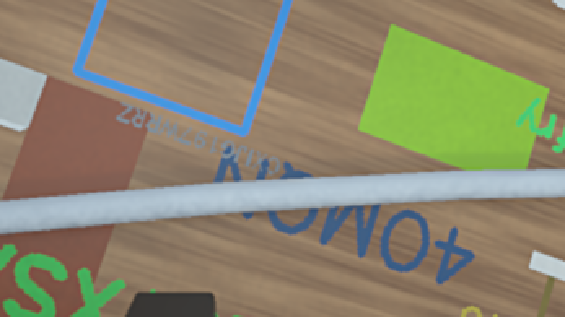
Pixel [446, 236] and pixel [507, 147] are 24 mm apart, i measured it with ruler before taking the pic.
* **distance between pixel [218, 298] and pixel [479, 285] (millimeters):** 56
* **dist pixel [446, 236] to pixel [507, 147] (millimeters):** 24
